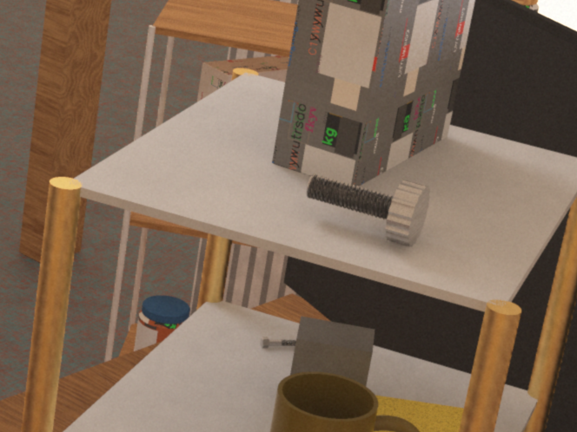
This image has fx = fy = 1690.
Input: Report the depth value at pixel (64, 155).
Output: 357.8 centimeters
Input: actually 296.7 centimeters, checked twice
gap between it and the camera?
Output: 296.7 centimeters
